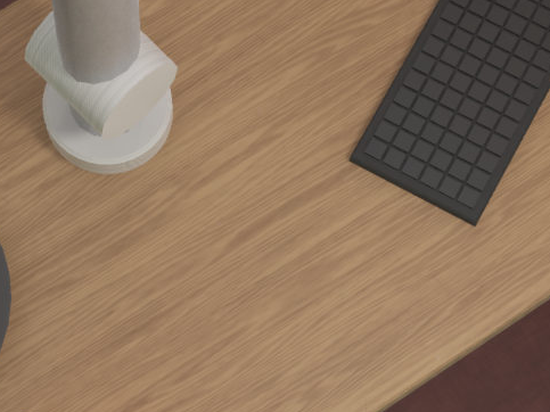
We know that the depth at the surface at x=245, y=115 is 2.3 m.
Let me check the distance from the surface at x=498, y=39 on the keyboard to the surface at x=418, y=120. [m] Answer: It comes to 0.14 m.
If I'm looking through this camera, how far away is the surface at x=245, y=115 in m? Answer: I'll go with the given 2.3 m.
